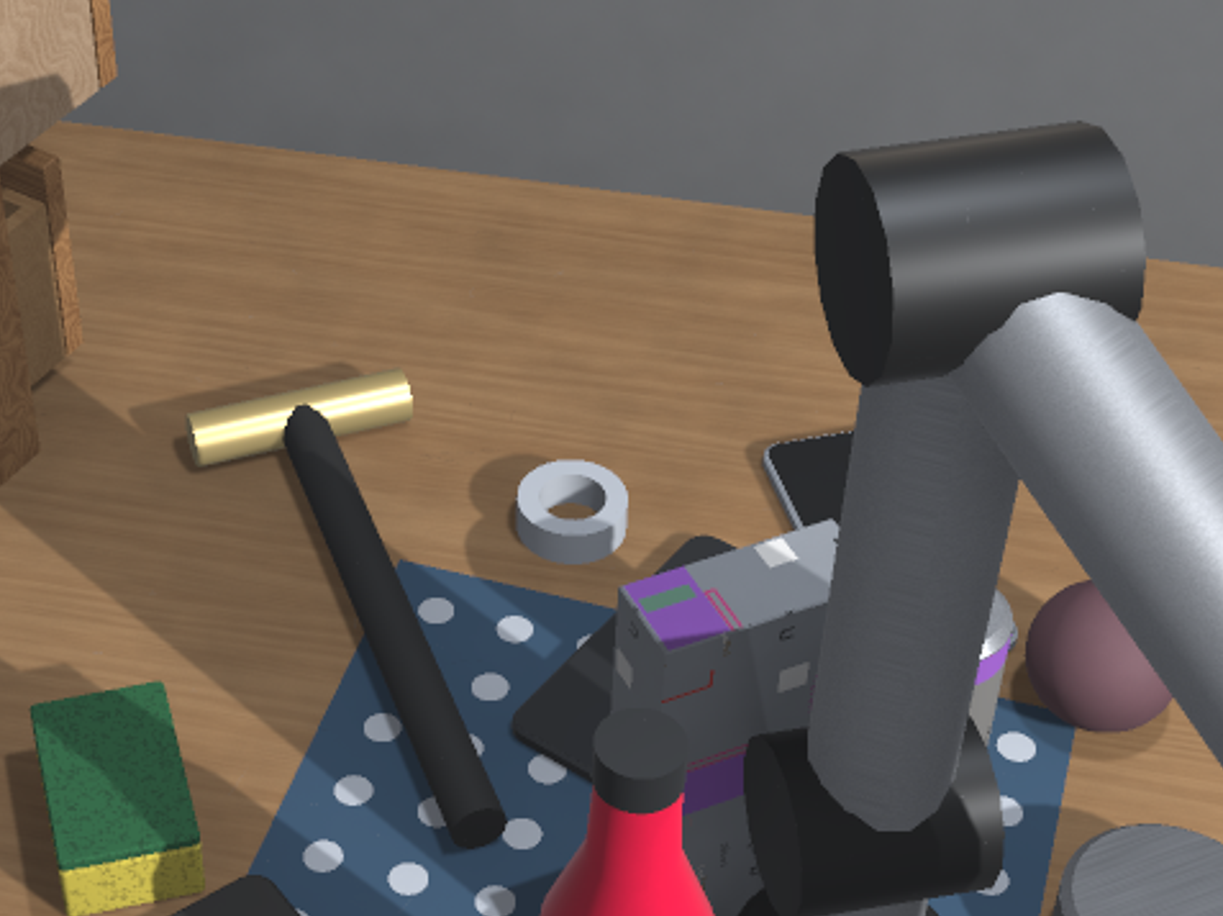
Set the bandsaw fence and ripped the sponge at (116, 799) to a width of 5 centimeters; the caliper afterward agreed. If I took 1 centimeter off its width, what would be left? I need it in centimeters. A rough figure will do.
4 centimeters
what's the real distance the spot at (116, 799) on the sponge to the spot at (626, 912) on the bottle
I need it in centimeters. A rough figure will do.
25 centimeters
